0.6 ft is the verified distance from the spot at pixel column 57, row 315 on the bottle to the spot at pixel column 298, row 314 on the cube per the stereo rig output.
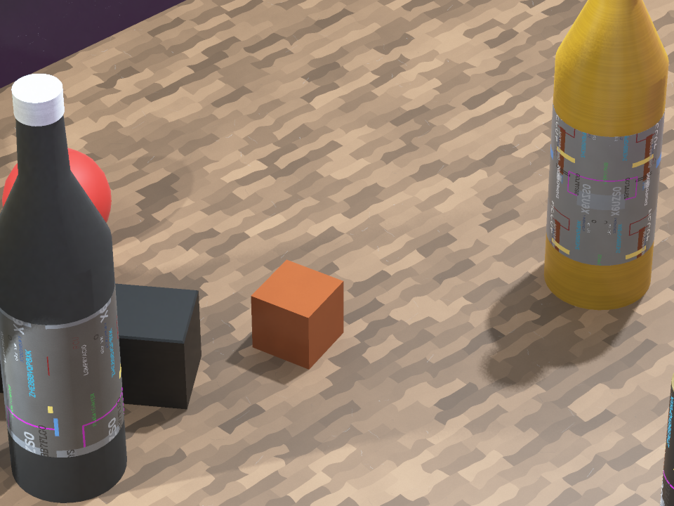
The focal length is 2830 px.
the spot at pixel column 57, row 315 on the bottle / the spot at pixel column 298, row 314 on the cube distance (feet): 0.6
